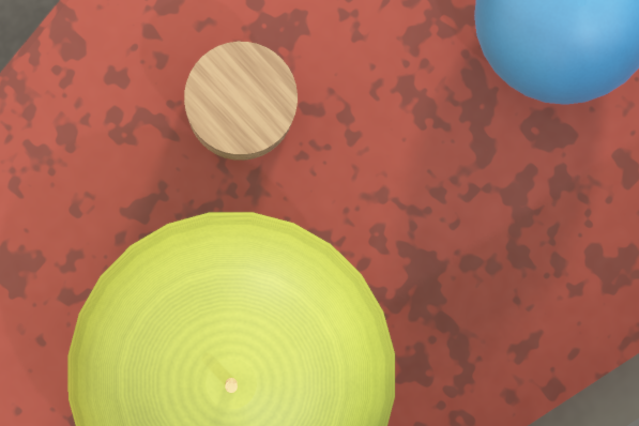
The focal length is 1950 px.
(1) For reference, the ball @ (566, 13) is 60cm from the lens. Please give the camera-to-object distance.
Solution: The range from the camera to the ball @ (566, 13) is 60cm.
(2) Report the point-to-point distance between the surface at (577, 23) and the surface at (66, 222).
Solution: The direct distance between the surface at (577, 23) and the surface at (66, 222) works out to 18cm.
